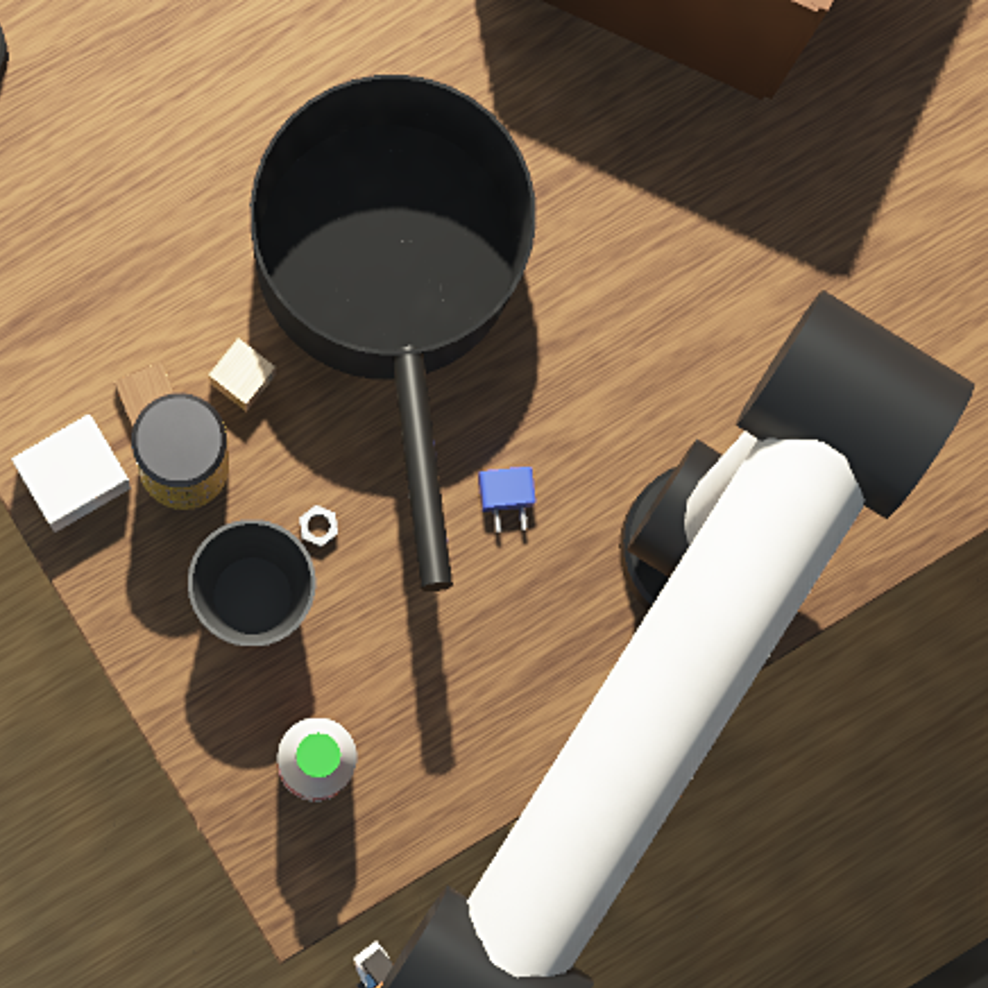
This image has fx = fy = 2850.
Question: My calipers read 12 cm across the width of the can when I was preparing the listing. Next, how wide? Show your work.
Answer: Actual size = 12.0 cm, as given
So the width is 12.0 cm.
